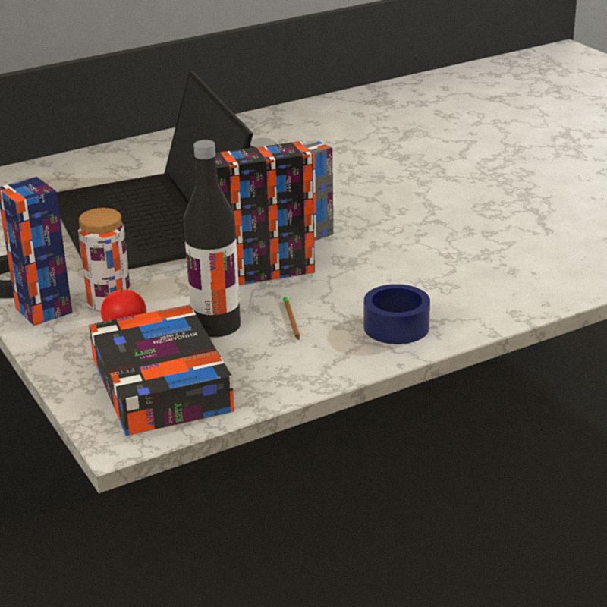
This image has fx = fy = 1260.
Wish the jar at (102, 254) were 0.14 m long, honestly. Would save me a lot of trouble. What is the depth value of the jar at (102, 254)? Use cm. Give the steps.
Physical size ≈ 13.4 cm
Opposite edges: (98, 209), (109, 294)
Size in pixels = √((109 − 98)² + (294 − 209)²) = 86 px
Depth = focal length × physical size ÷ size in pixels = 1260 × 13.4 ÷ 86 = 196.3 cm
